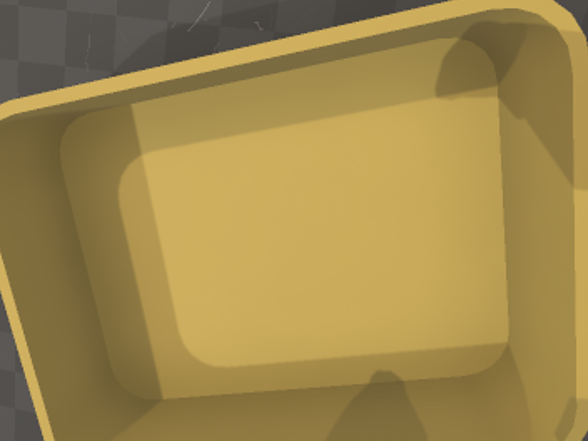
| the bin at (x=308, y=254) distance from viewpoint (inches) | 11.4 |
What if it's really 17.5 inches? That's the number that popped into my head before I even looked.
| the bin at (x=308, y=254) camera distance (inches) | 11.4 |
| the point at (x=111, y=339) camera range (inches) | 11.9 |
